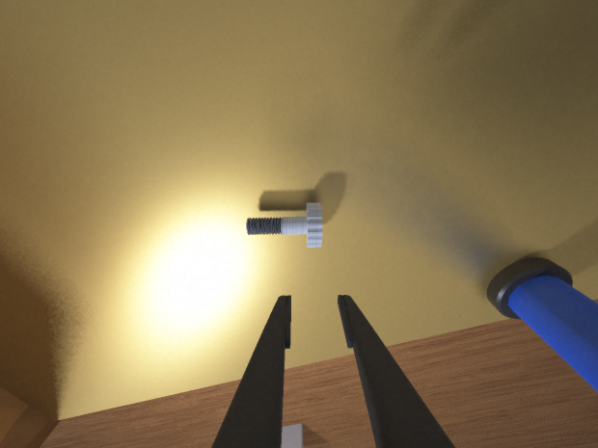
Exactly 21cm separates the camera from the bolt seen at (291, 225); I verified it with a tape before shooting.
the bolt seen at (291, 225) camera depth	21cm
